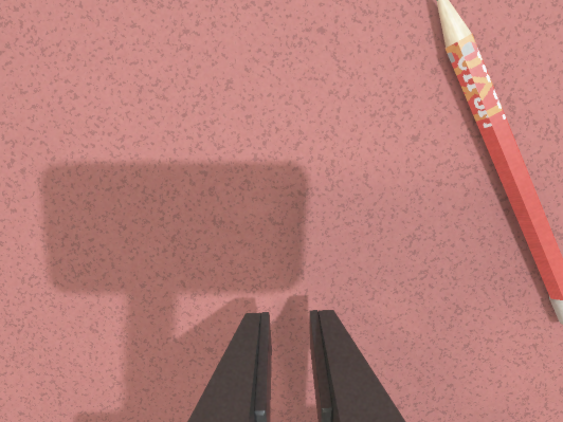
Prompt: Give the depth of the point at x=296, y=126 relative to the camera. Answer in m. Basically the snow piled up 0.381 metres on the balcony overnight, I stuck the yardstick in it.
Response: 0.108

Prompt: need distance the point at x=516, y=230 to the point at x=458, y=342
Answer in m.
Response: 0.042

